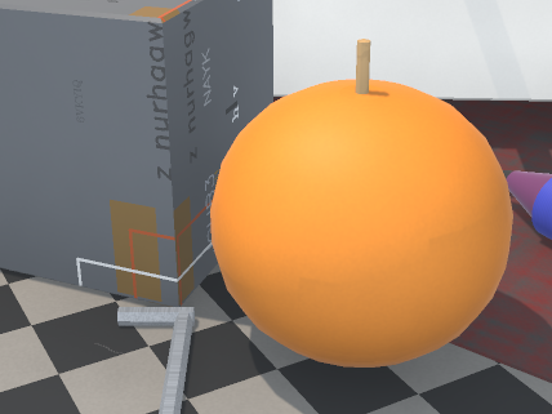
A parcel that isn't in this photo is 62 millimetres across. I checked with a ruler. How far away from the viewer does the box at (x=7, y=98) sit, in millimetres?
201 millimetres, roughly.

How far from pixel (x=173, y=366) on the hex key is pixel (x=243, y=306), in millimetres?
The distance is about 20 millimetres.

